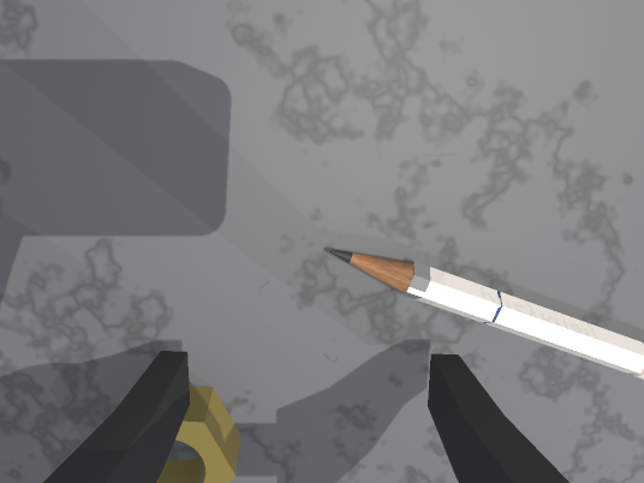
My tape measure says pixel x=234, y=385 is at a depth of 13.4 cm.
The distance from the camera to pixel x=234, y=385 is 13.4 cm.
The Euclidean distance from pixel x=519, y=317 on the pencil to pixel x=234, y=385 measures 7.4 cm.
